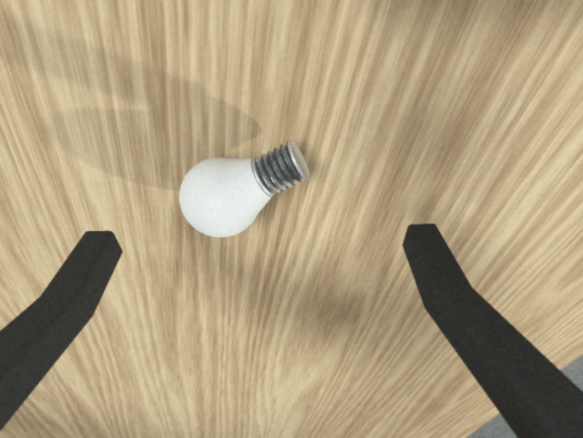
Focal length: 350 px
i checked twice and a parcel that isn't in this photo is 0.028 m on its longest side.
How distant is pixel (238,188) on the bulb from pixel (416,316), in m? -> 0.168 m.
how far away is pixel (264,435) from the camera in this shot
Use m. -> 0.376 m.
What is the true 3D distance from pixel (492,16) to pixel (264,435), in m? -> 0.41 m.
